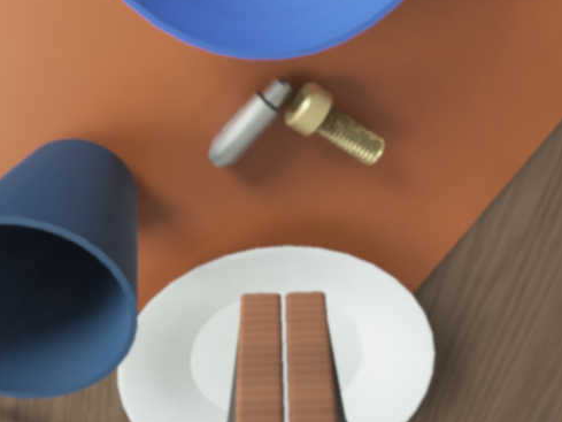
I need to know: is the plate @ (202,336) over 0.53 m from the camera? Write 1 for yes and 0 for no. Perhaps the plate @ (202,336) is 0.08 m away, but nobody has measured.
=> 0.
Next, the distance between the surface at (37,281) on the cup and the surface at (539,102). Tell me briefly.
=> Approximately 0.28 m.
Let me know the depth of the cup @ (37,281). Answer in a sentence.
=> I'd estimate 0.3 m.
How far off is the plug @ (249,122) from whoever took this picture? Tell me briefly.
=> 0.29 m or so.
